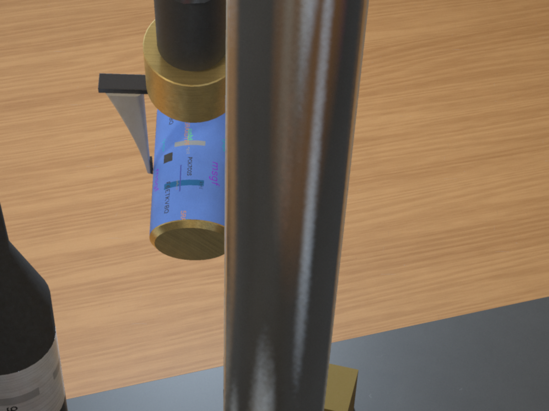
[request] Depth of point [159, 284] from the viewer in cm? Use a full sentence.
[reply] The depth of point [159, 284] is 190.3 cm.
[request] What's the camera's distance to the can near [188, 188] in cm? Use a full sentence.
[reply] The camera depth at the can near [188, 188] is 78.7 cm.
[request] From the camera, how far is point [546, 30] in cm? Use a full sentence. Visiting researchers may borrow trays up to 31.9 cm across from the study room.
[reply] The distance from the camera to point [546, 30] is 265 cm.
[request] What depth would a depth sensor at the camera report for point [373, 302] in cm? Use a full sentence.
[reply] Point [373, 302] has a depth from the camera of 188.3 cm.
